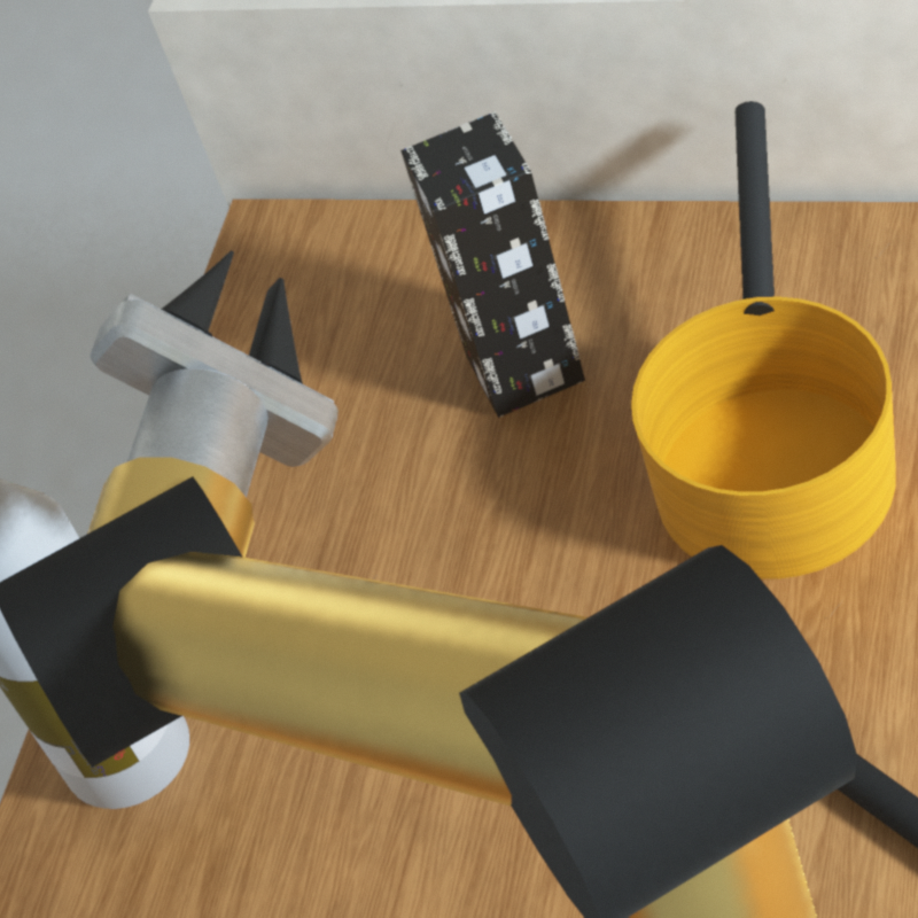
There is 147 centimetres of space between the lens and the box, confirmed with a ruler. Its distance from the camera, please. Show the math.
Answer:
Depth = 147.0 cm, as given
There's nothing to calculate: the depth is 147.0 cm.
